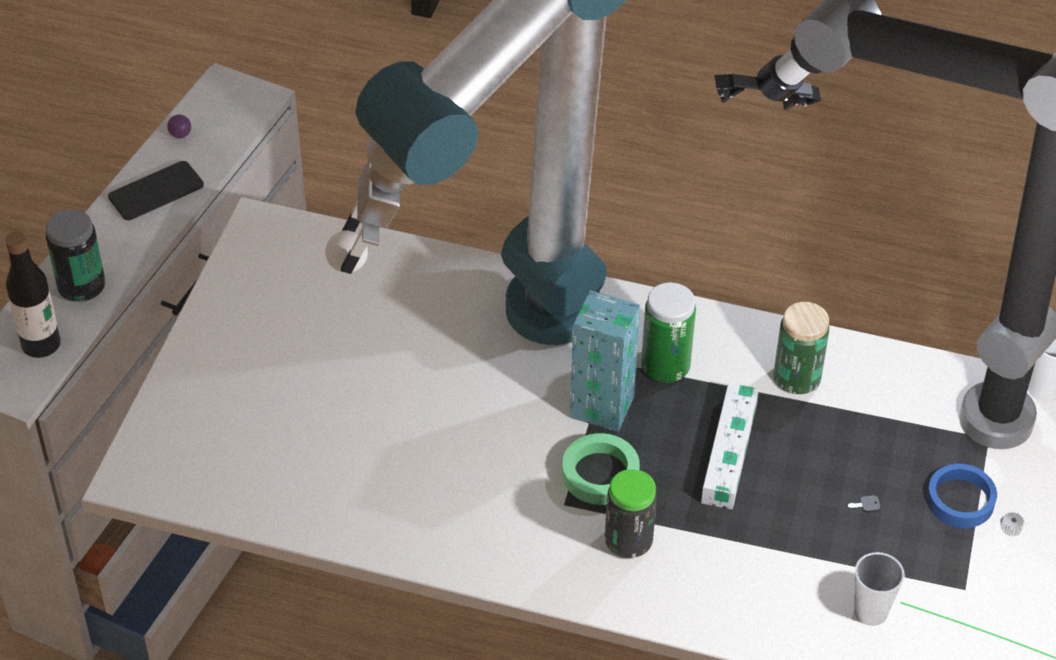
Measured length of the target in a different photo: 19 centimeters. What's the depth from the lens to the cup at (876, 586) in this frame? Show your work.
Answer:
Real size: about 9.8 cm
Opposite edges: (878, 625), (879, 553)
Apparent size = sqrt((879 - 878)^2 + (625 - 553)^2) = 72 px
Focal length: about 2220 px
Distance from the camera = focal length * real size / apparent size = 2220 * 9.8 / 72 = 302.2 cm
